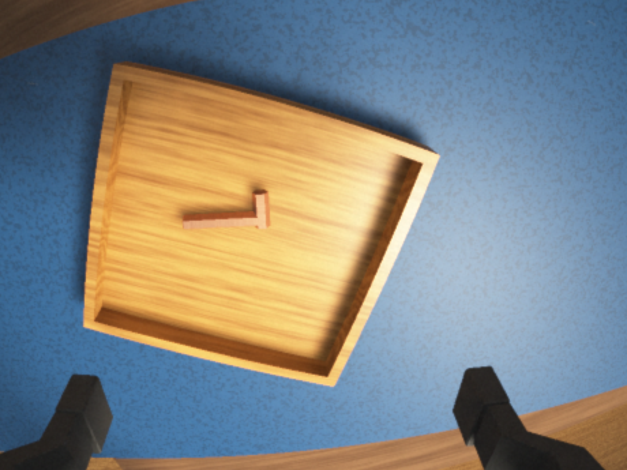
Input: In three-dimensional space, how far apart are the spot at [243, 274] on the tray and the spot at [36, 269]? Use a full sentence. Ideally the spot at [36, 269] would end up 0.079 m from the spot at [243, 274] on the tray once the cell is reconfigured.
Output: From the spot at [243, 274] on the tray to the spot at [36, 269] it is 0.117 m.
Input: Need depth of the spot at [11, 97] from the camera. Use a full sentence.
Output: The spot at [11, 97] sits 0.171 m from the camera.
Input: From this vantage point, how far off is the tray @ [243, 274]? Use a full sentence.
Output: The z-distance from the camera to the tray @ [243, 274] is 0.217 m.
